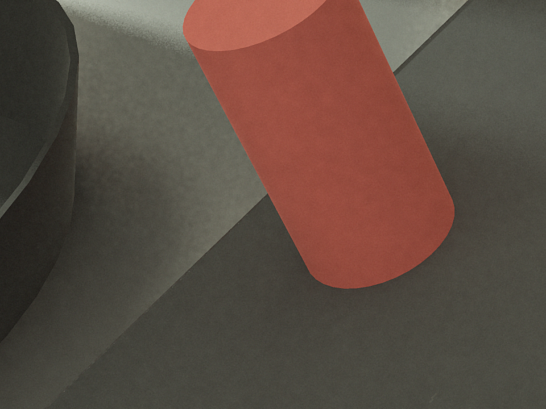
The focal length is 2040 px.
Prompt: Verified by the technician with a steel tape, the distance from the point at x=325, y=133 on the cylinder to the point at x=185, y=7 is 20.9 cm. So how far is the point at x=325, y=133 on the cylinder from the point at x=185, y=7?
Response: Straight line: 20.9 cm.

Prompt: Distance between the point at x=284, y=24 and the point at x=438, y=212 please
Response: It comes to 7.7 cm.

